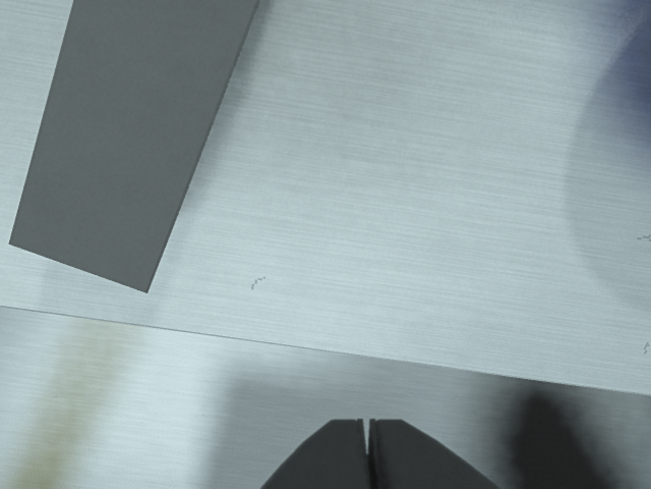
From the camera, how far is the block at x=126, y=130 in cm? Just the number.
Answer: 14.3
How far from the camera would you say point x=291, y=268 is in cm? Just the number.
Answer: 20.5
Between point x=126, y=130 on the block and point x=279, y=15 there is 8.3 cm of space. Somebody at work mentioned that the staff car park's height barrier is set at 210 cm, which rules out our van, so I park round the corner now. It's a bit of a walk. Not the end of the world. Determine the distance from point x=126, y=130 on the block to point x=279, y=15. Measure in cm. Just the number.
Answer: 8.3
